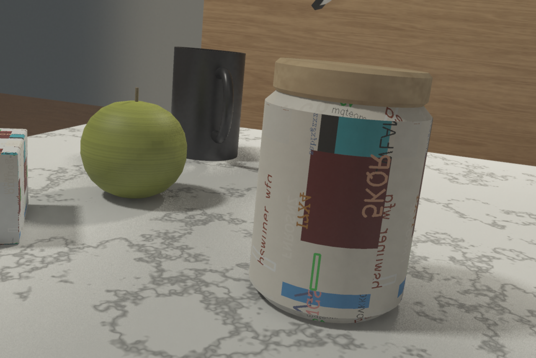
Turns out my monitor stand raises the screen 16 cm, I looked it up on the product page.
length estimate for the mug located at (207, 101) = 11 cm
